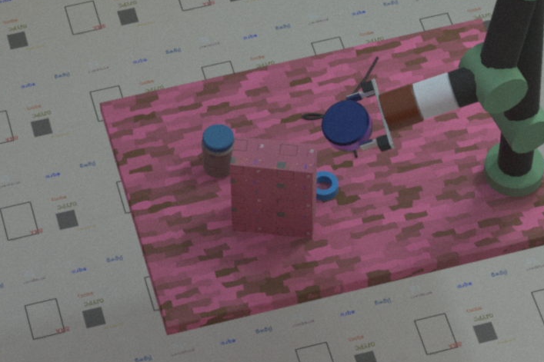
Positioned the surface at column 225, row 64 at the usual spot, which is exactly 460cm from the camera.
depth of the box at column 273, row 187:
348cm.
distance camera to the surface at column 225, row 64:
460cm.
